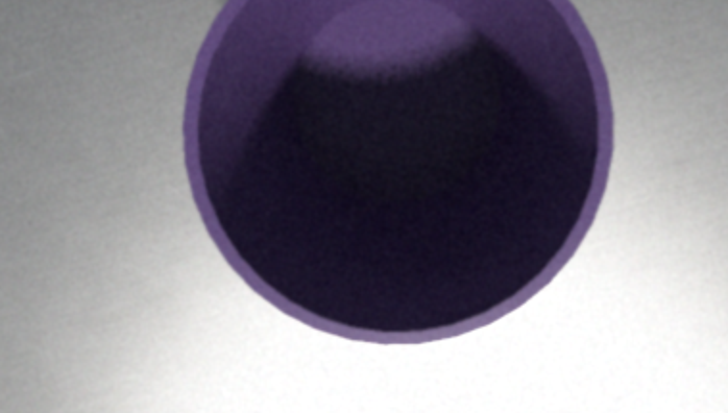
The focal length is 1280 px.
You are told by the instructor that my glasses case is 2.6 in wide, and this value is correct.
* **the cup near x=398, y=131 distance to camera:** 13 in
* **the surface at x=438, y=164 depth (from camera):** 13 in
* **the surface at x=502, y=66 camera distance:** 13 in
